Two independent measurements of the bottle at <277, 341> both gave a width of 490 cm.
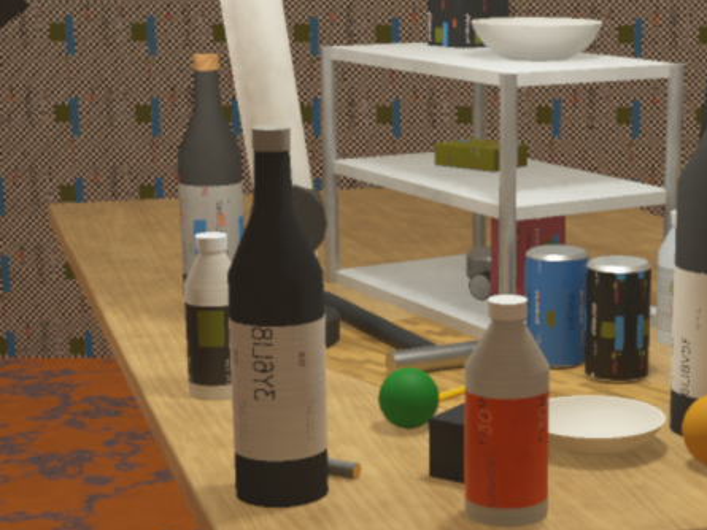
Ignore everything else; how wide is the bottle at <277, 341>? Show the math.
490 cm can't be right, so I'll go by the picture.
Distance from the camera ≈ 130.4 cm
Edges: (230, 317), (323, 315)
Size in pixels = √((323 − 230)² + (317 − 315)²) = 93 px
Focal length ≈ 1650 px
True size = distance from the camera × size in pixels / focal length = 130.4 × 93 / 1650 = 7.3 cm
